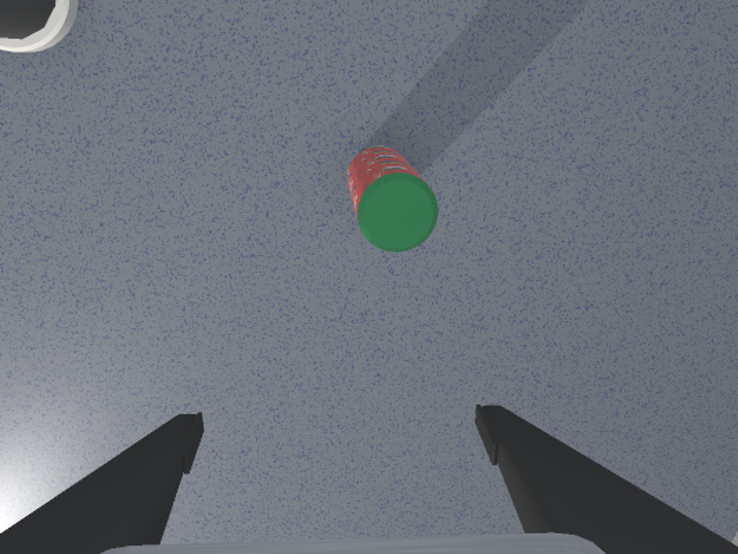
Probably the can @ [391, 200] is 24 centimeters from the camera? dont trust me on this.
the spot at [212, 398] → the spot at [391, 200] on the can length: 30 centimeters
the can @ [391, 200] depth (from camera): 38 centimeters
